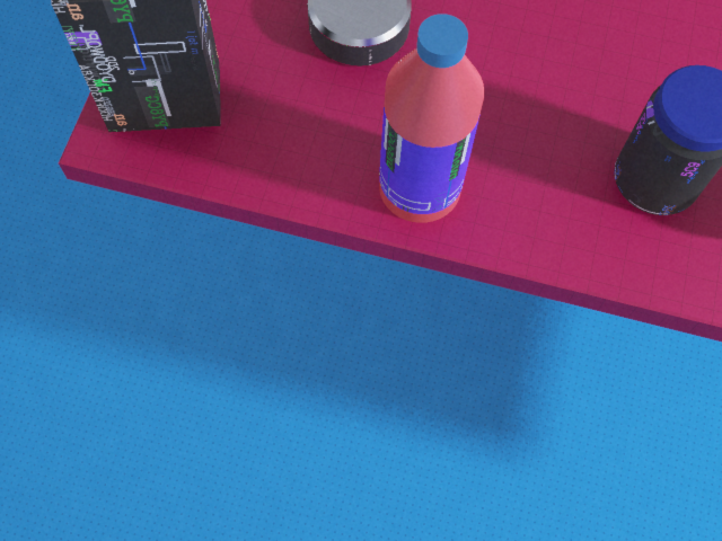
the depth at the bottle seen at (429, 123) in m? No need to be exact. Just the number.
0.59
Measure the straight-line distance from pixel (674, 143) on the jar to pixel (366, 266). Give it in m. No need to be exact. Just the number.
0.81
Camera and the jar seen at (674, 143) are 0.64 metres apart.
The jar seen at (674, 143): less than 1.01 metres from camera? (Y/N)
Y
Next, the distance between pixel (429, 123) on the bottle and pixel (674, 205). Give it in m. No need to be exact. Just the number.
0.23
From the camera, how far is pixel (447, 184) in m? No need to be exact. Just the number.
0.67
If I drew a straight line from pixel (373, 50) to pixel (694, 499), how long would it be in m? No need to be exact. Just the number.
0.85
